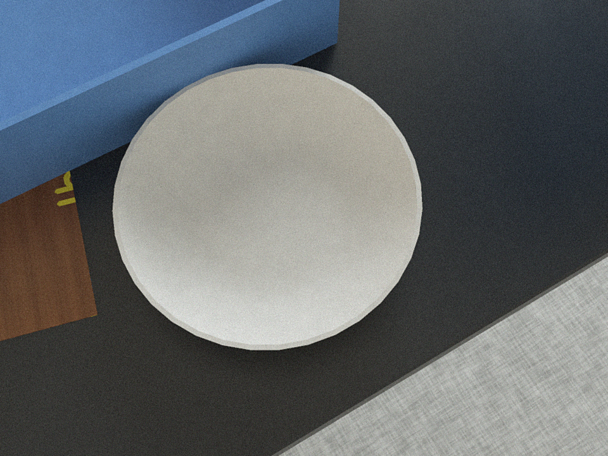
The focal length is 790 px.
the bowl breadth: 0.185 m
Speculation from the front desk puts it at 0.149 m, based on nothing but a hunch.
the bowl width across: 0.185 m
